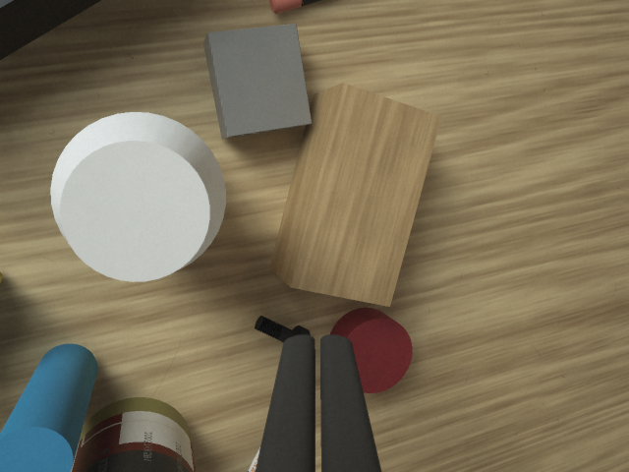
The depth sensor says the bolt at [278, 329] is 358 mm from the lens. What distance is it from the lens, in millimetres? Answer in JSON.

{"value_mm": 358}

